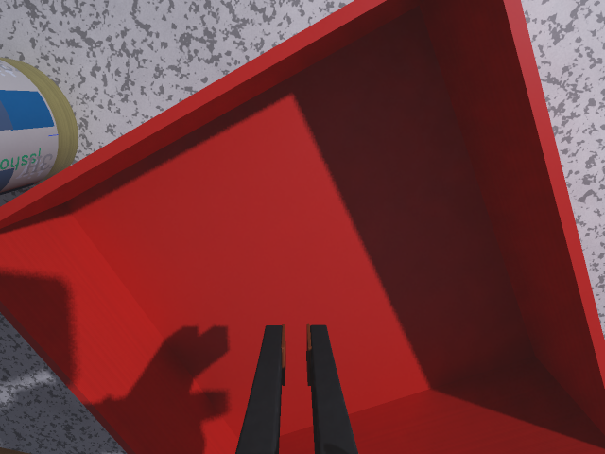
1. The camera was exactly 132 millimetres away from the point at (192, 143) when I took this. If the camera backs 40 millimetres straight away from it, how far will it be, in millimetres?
172 millimetres.
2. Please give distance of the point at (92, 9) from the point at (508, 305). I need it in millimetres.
204 millimetres.
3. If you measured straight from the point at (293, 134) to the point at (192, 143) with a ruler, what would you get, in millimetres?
40 millimetres.
